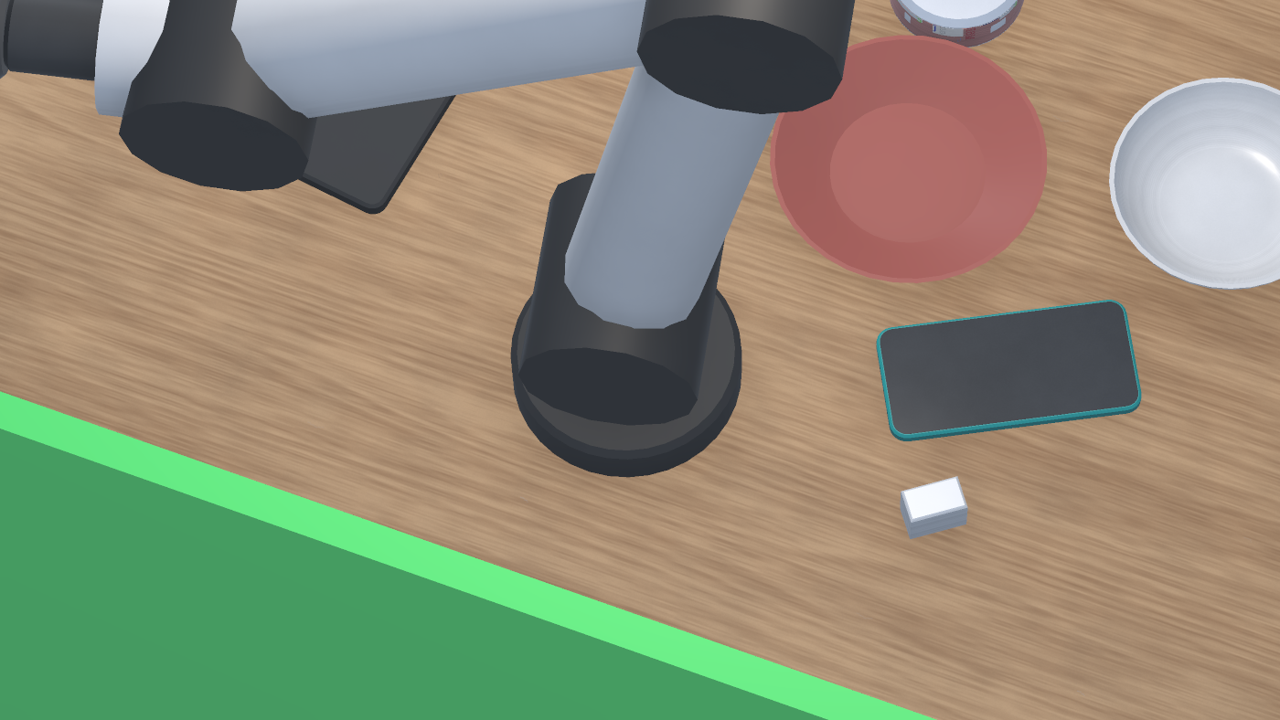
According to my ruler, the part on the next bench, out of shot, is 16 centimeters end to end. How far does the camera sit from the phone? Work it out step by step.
True span ≈ 15.3 cm
Opposite edges: (882, 386), (1134, 354)
Span in the image = sqrt((1134 - 882)^2 + (386 - 354)^2) = 254 px
Focal length ≈ 5500 px
Distance from the camera = focal length * true span / span in the image = 5500 * 15.3 / 254 = 331.3 cm
